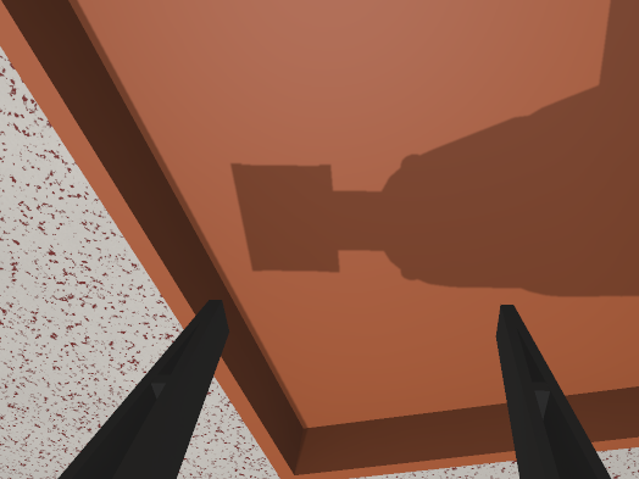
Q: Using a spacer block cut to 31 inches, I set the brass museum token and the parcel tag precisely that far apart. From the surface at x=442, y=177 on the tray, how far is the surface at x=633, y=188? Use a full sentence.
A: Taking depth into account, the surface at x=442, y=177 on the tray and the surface at x=633, y=188 are 2 inches apart.
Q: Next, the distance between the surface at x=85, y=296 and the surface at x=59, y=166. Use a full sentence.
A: The surface at x=85, y=296 and the surface at x=59, y=166 are 1.9 inches apart.
